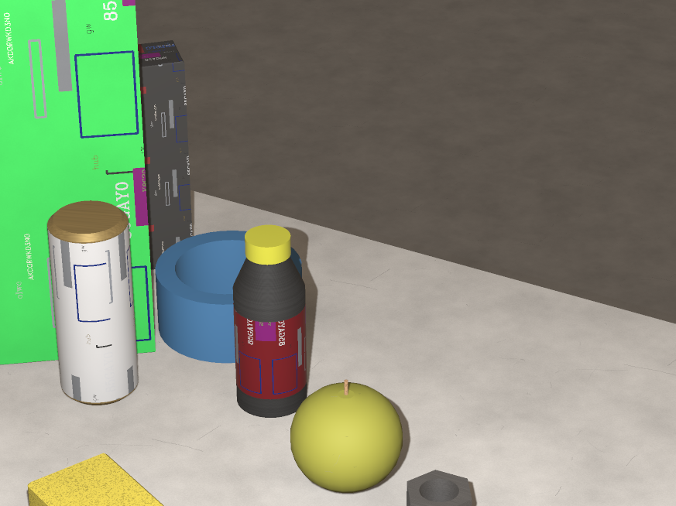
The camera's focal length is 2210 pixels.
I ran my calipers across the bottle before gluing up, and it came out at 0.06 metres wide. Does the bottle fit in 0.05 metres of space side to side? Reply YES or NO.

NO

